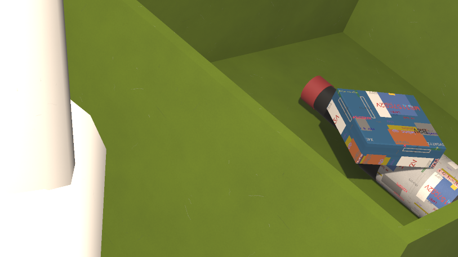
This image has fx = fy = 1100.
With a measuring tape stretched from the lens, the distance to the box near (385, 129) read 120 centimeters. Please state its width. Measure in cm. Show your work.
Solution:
Depth: about 120.0 cm (from the question)
Edge pixels: (335, 124), (436, 133)
Apparent span = sqrt((436 - 335)^2 + (133 - 124)^2) = 101 px
Actual span = depth * apparent span / focal length = 120.0 * 101 / 1100 = 11.0 cm
